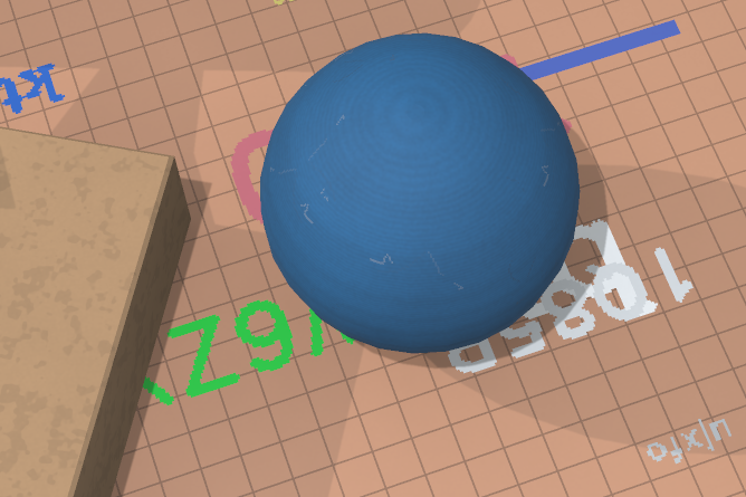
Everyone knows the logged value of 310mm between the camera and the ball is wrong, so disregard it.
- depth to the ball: 364mm.
